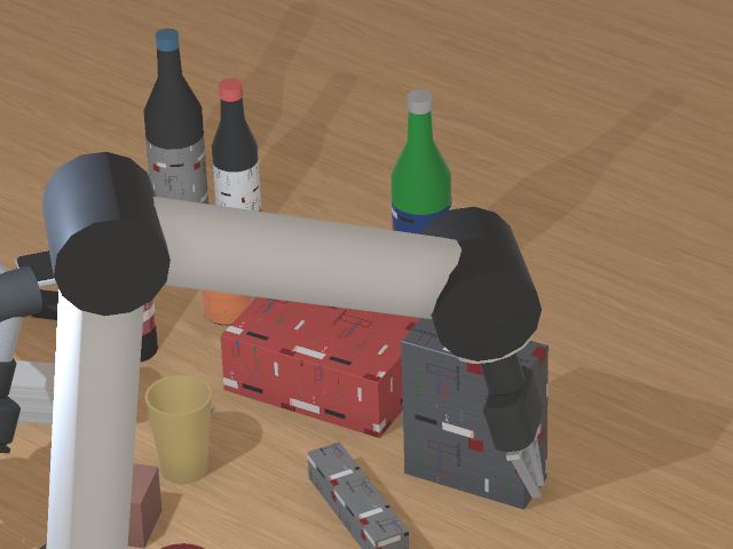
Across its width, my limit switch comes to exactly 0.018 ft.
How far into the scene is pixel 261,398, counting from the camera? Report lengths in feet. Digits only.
11.6
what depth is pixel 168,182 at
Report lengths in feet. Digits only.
12.4
